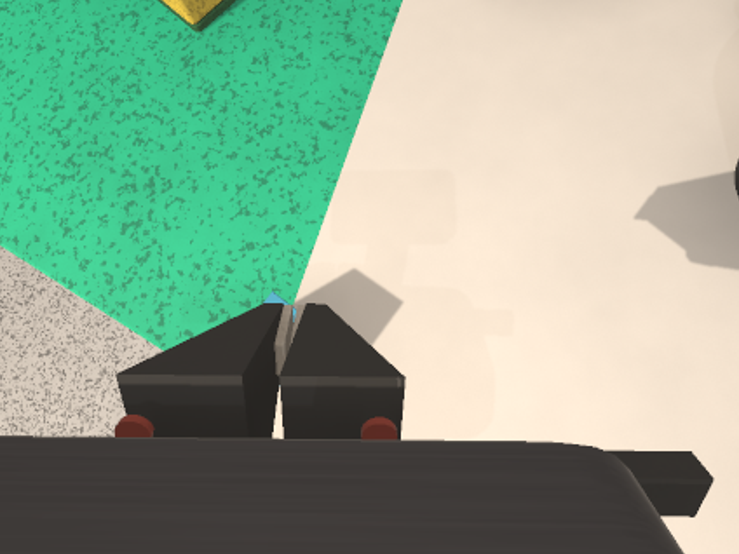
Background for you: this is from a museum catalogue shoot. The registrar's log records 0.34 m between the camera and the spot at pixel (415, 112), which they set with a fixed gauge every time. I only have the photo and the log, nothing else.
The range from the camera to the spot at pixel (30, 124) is 0.38 m.
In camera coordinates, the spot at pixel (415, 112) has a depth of 0.34 m.
